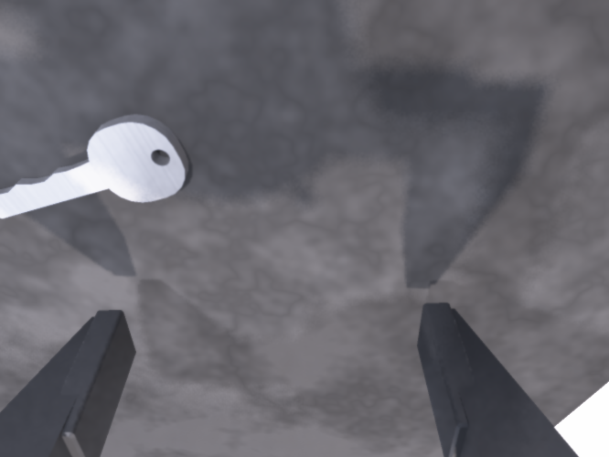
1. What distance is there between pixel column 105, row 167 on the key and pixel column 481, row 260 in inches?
3.5
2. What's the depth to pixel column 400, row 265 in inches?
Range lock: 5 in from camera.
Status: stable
5
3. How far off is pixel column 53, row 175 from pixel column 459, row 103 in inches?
3.4
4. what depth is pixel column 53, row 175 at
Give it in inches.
4.4
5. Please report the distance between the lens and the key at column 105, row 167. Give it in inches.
4.3
